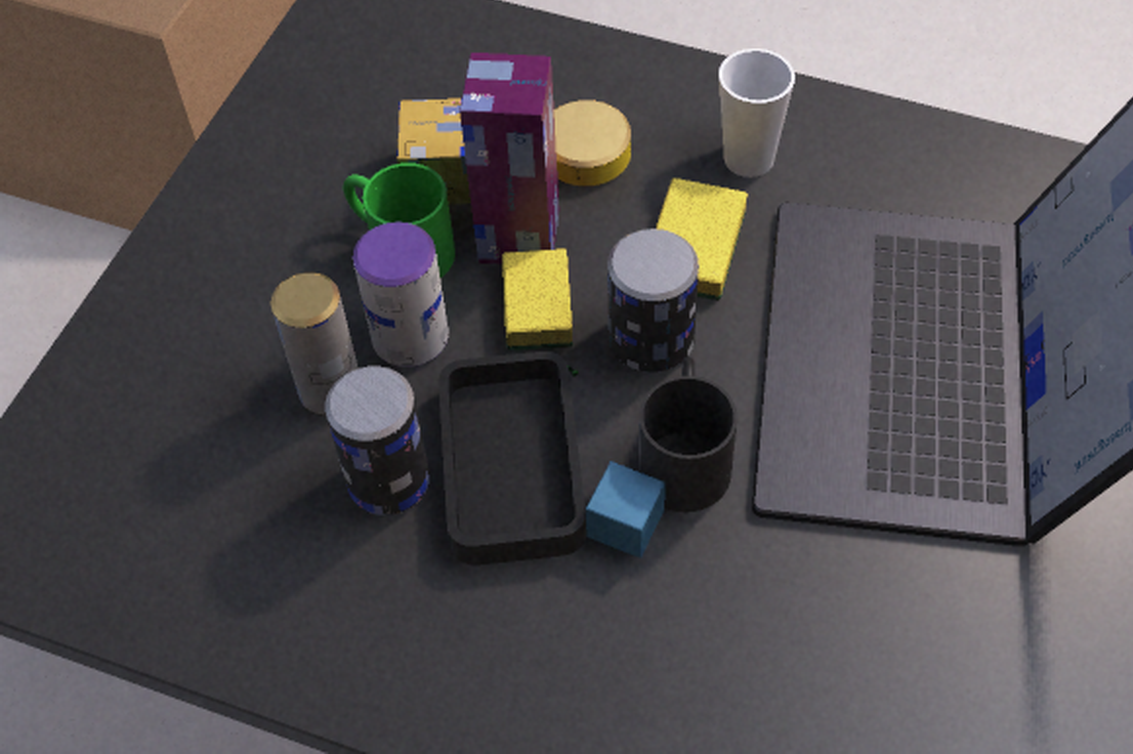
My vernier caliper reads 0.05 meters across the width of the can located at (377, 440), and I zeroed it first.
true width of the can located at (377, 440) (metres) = 0.05
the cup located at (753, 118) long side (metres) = 0.09
